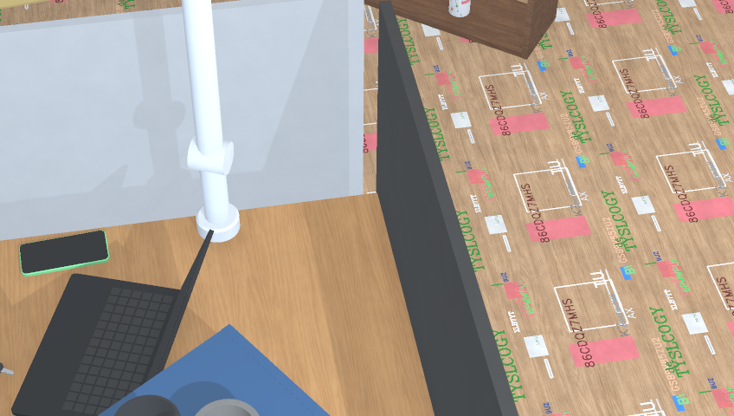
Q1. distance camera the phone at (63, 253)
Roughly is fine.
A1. ~8 feet.

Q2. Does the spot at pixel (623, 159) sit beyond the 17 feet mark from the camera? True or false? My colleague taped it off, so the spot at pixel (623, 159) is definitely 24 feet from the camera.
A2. True.

